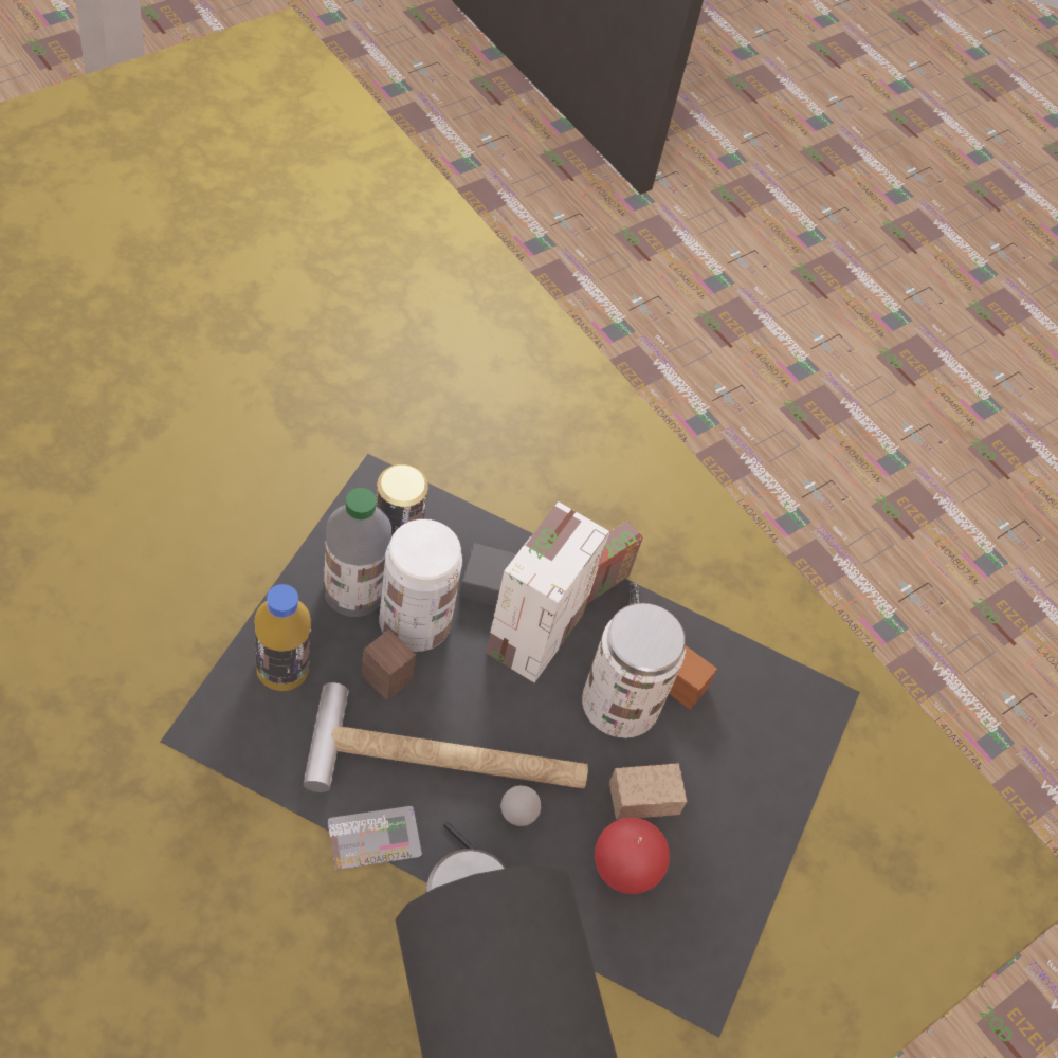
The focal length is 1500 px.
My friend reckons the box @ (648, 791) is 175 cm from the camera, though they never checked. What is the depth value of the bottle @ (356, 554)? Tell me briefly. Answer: Approximately 152 cm.
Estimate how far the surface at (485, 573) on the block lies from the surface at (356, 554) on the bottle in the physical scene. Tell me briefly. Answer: The distance is about 17 cm.
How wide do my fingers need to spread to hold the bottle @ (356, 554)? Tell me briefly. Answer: Looks like 6 cm.
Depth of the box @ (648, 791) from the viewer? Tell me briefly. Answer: I'd estimate 151 cm.
